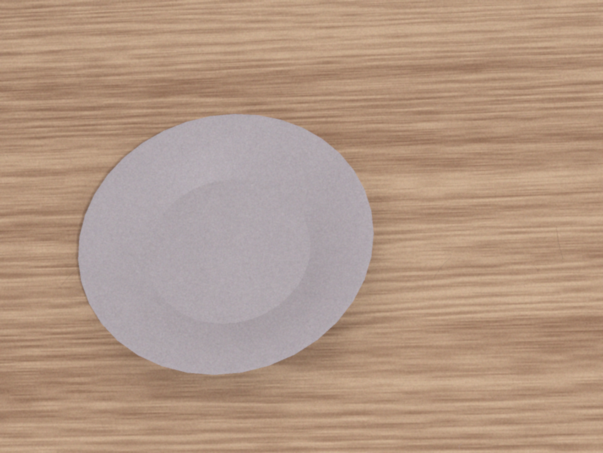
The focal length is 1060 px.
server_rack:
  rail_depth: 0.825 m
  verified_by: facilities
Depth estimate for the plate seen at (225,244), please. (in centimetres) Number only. 62
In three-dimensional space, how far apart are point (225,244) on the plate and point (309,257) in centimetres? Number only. 5
